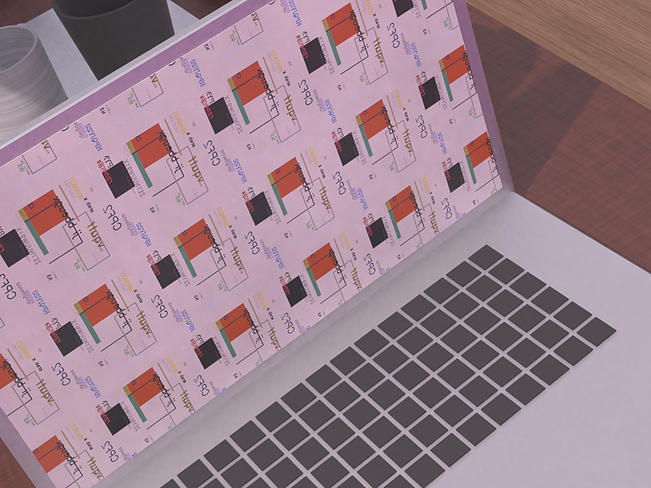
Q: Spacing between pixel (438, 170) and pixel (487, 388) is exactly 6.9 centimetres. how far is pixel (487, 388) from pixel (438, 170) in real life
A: 6.9 centimetres
